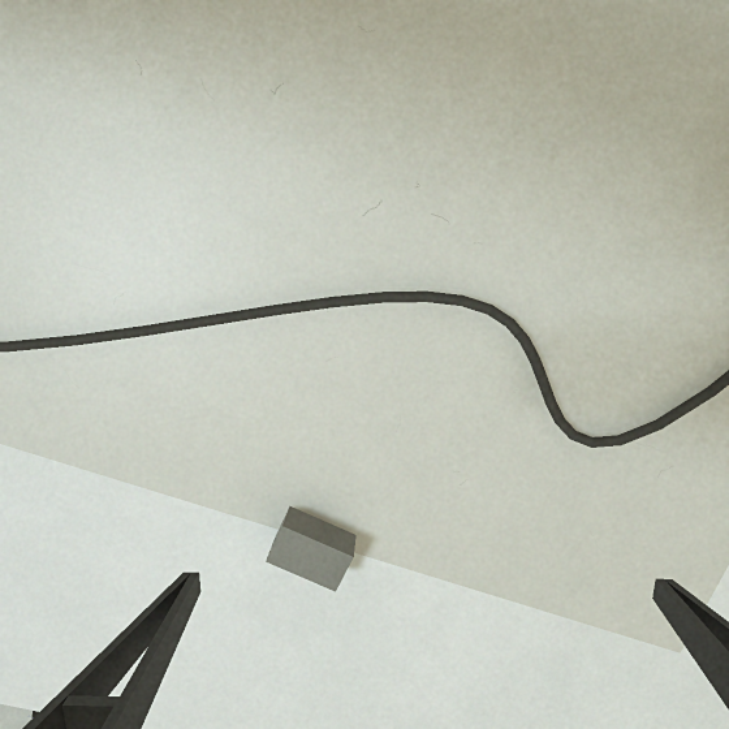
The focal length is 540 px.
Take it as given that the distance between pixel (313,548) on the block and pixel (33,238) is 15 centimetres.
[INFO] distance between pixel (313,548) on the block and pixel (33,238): 15 centimetres
